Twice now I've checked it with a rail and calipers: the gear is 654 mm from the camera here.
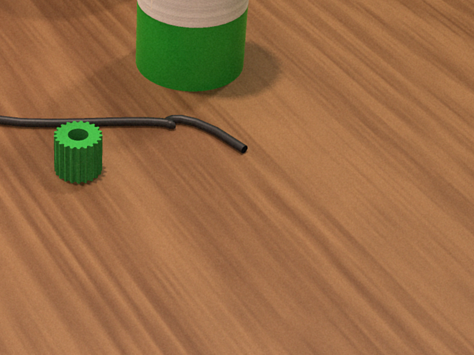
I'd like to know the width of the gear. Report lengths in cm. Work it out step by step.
Depth = 65.4 cm (as stated)
Endpoints: (54, 152), (101, 152)
Apparent size = 101 − 54 = 47 px
Focal length ≈ 1350 px
Actual size = depth × apparent size / focal length = 65.4 × 47 / 1350 = 2.3 cm
